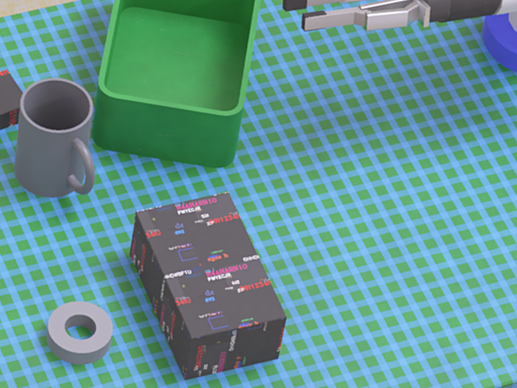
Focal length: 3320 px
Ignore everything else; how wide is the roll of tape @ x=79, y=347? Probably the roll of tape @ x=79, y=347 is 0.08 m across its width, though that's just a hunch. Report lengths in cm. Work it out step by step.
Depth ≈ 329.4 cm
Edge pixels: (47, 333), (112, 333)
Span in the image = 112 − 47 = 65 px
Actual span = depth × span in the image / focal length = 329.4 × 65 / 3320 = 6.4 cm
